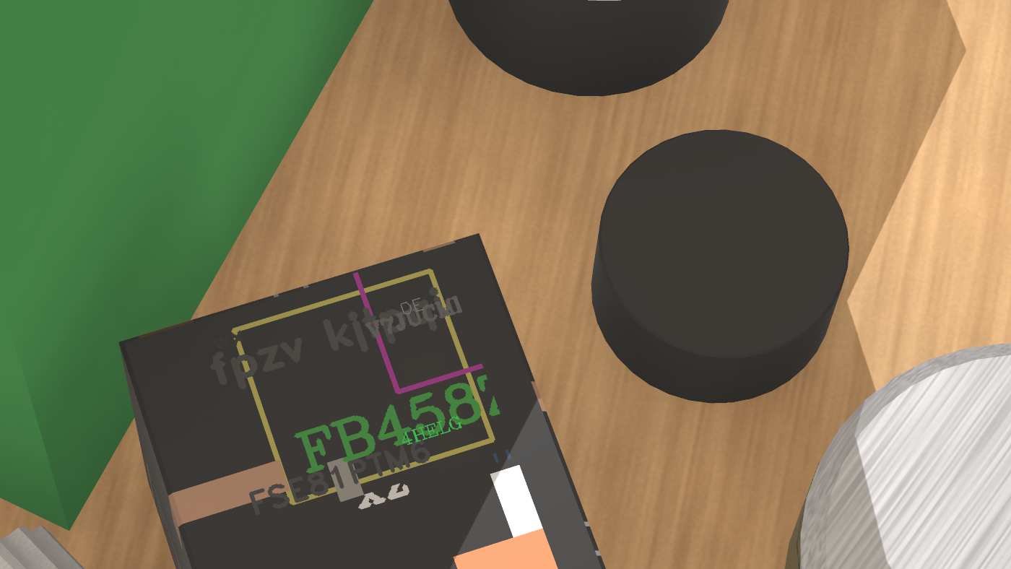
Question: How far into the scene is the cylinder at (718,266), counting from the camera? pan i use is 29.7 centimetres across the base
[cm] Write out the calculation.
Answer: Physical span ≈ 4.7 cm
Opposite edges: (599, 229), (836, 302)
Span in pixels = √((836 − 599)² + (302 − 229)²) = 248 px
Focal length ≈ 3040 px
Distance = focal length × physical span ÷ span in pixels = 3040 × 4.7 ÷ 248 = 57.6 cm
